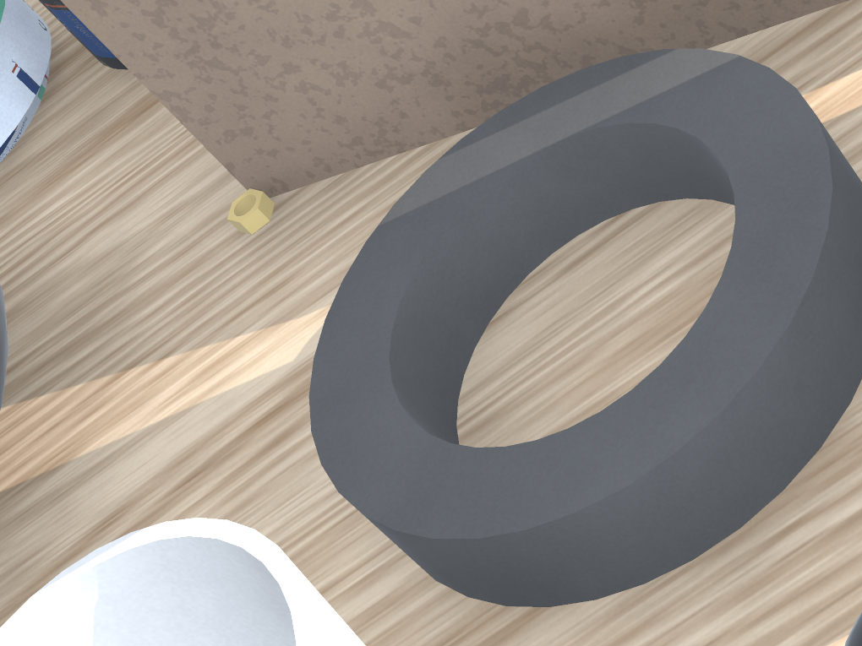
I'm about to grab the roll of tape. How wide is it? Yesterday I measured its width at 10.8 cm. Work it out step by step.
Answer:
Real size = 10.8 cm (from the question)
There's nothing to calculate: the width is 10.8 cm.
